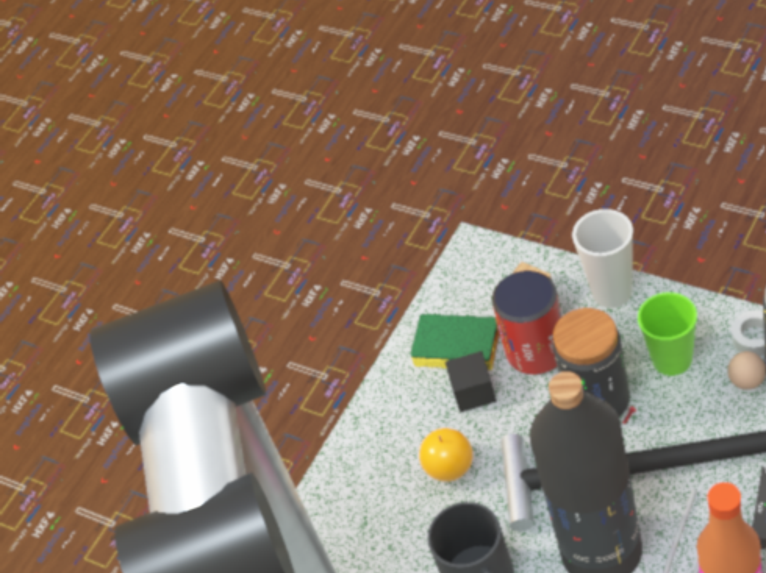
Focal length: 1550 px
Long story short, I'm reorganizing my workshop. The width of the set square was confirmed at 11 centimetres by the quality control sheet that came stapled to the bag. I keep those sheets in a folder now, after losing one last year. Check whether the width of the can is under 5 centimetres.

no

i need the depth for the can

about 172 centimetres

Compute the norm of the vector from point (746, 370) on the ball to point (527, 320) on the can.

about 25 centimetres

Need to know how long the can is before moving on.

about 12 centimetres

